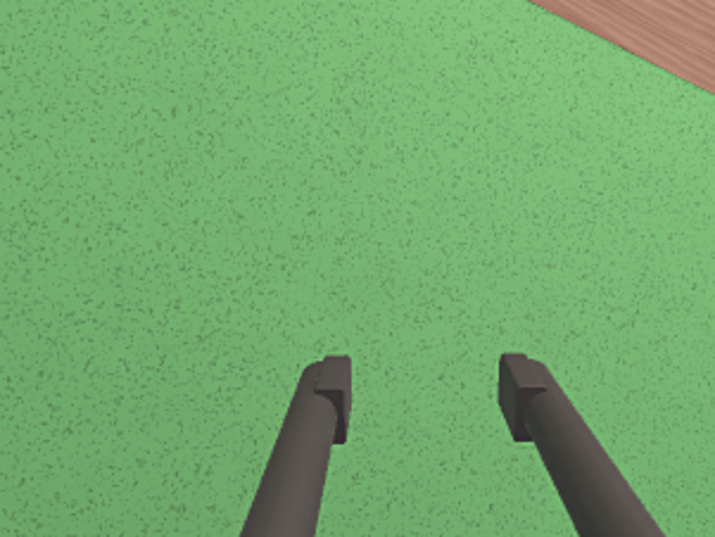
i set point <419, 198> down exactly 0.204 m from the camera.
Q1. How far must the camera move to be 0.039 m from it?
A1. 0.165 m

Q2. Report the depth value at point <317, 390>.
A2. 0.117 m

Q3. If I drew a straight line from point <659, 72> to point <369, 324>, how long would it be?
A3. 0.203 m

